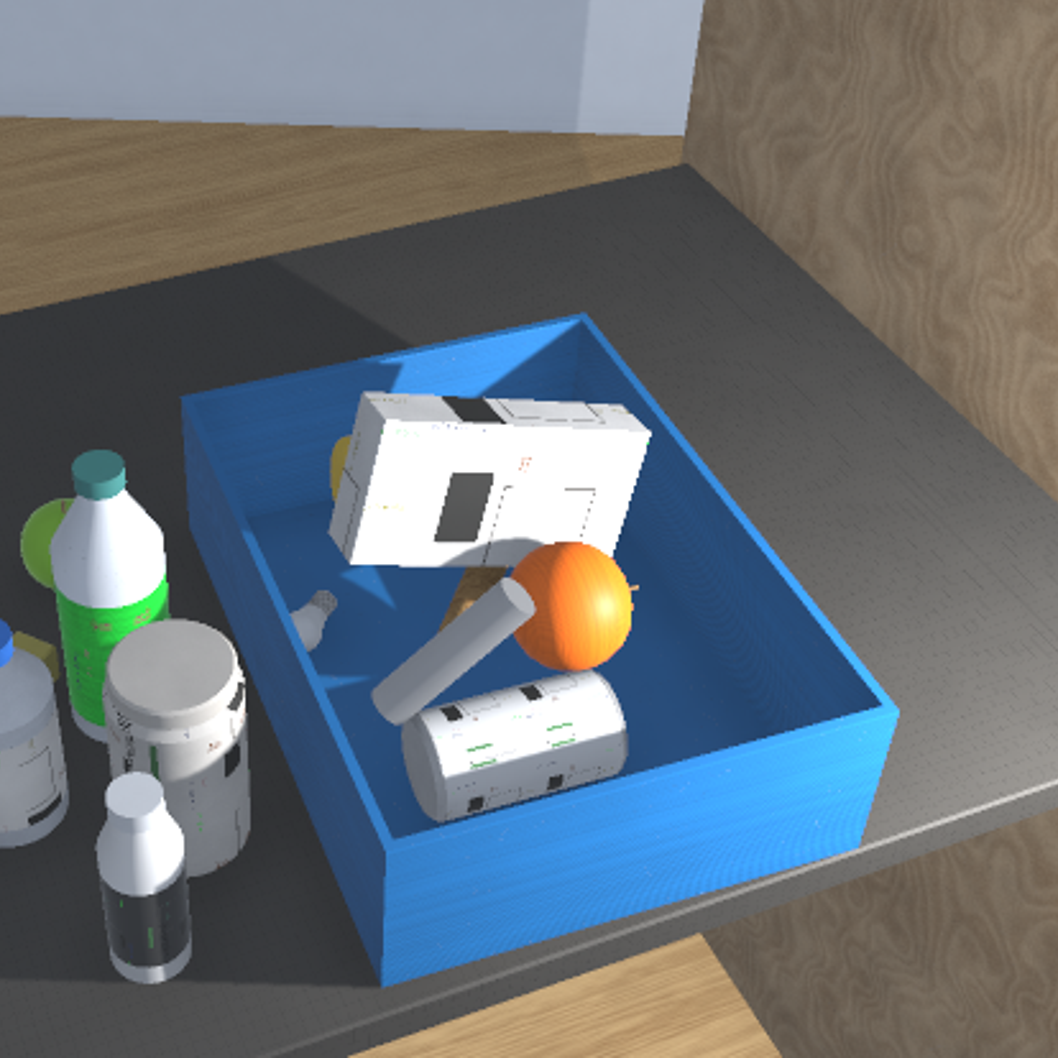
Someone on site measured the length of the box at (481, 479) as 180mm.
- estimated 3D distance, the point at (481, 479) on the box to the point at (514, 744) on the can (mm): 155
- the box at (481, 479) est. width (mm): 102
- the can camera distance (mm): 1002
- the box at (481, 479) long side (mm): 180
